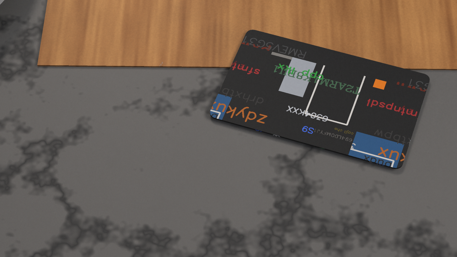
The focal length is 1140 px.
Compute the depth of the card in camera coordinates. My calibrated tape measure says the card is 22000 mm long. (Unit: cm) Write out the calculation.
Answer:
22000 mm can't be right, so I'll go by the picture.
Physical span ≈ 8.6 cm
Opposite edges: (228, 71), (415, 123)
Span in the image = √((415 − 228)² + (123 − 71)²) = 194 px
Depth = focal length × physical span ÷ span in the image = 1140 × 8.6 ÷ 194 = 50.5 cm
